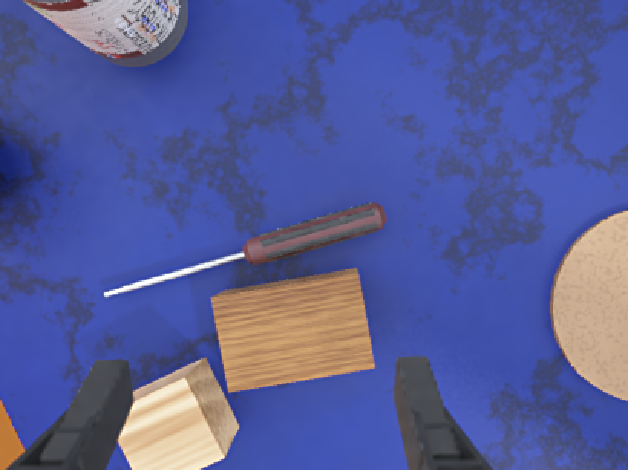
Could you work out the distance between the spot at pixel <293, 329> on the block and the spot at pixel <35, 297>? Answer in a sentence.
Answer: The Euclidean distance from the spot at pixel <293, 329> on the block to the spot at pixel <35, 297> measures 0.135 m.
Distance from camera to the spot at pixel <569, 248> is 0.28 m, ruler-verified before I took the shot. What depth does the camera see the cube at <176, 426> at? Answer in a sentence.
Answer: The range from the camera to the cube at <176, 426> is 0.249 m.
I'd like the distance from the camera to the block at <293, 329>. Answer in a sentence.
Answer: The camera sees the block at <293, 329> at a depth of 0.258 m.
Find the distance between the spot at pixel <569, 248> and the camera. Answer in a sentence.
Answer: Measured from the camera, the spot at pixel <569, 248> is 0.28 m away.
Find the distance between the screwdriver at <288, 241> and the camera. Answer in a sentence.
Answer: The range from the camera to the screwdriver at <288, 241> is 0.272 m.
